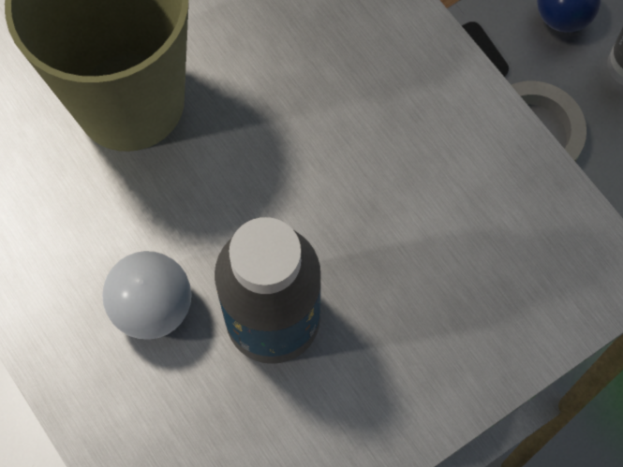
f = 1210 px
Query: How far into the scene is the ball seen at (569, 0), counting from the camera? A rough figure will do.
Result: 1.26 meters
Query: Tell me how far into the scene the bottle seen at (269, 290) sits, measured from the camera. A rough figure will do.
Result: 0.51 meters
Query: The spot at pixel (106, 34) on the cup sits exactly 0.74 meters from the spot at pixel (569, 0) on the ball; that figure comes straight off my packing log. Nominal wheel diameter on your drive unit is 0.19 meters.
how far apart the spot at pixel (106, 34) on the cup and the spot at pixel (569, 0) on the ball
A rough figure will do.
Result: 0.74 meters
